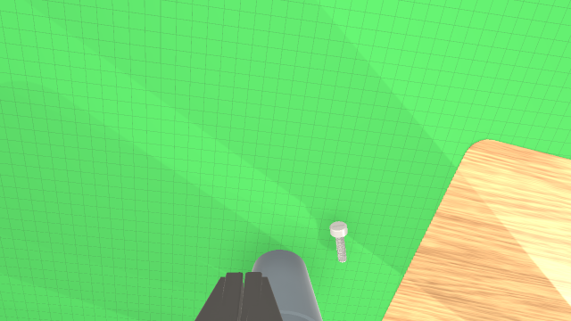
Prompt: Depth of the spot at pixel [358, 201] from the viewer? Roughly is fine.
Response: 13 inches

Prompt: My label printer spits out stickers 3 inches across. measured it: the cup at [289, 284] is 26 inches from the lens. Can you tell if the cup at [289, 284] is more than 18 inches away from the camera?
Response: yes

